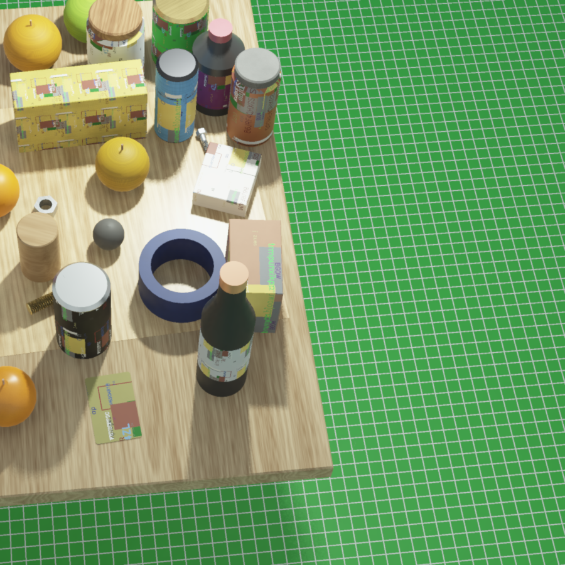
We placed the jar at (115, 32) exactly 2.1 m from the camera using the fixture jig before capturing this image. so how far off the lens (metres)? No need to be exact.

2.1 m

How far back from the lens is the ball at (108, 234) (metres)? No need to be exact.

2 m

